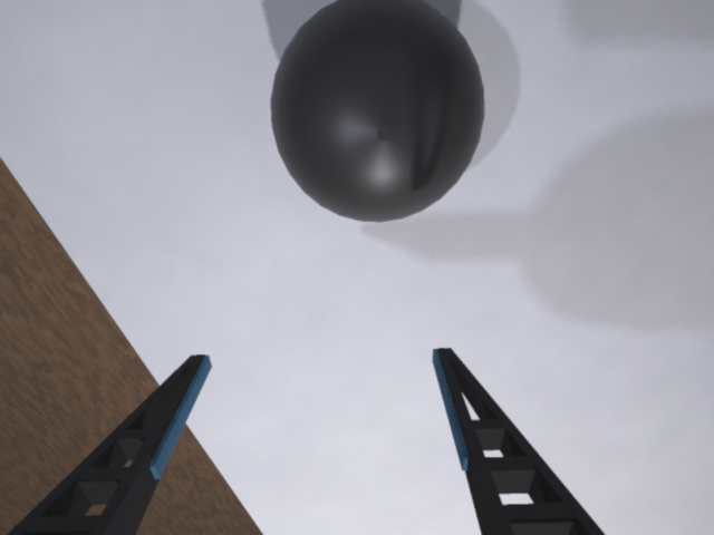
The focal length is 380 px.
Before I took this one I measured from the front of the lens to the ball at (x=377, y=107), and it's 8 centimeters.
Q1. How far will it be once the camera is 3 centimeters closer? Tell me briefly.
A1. That would be 5 centimeters.

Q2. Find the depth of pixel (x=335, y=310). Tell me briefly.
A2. It's 17.5 centimeters away.

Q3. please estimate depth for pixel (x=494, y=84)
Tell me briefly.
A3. That's 13.2 centimeters.

